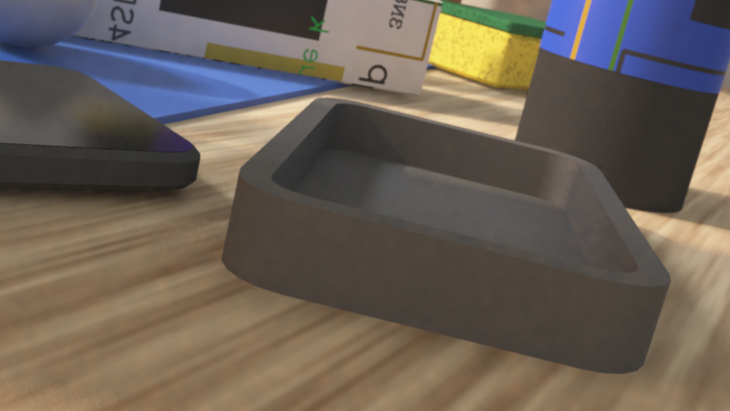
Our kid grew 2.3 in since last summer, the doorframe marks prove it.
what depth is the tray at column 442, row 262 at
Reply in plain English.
Maybe 6.3 in.
